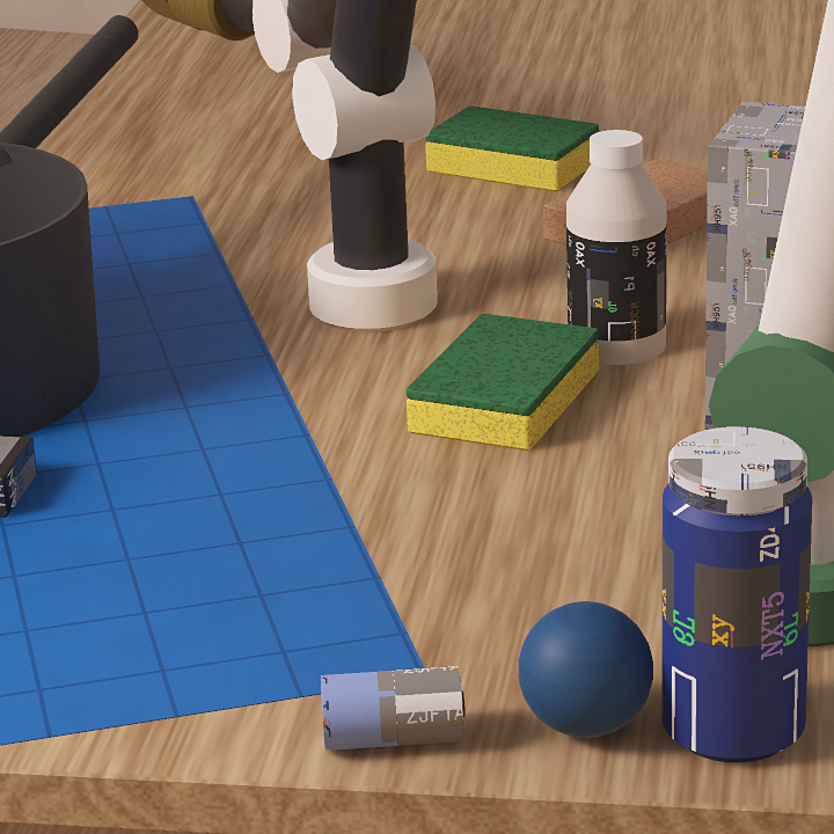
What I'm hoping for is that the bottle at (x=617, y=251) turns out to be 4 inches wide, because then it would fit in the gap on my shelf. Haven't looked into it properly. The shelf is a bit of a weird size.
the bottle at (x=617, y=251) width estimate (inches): 2
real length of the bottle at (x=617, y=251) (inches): 5
